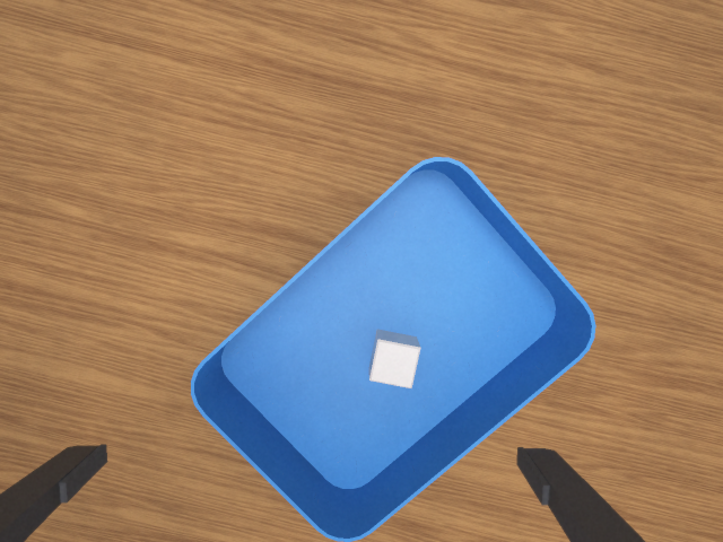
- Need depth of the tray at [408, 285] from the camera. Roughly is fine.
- 29 centimetres.
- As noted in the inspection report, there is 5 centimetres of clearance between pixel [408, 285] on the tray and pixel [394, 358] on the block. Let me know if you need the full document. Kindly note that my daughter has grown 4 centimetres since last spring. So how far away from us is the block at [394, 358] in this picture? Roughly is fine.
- 28 centimetres.
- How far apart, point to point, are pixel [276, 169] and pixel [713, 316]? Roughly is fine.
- 30 centimetres.
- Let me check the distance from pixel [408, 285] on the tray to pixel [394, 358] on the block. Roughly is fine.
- 5 centimetres.
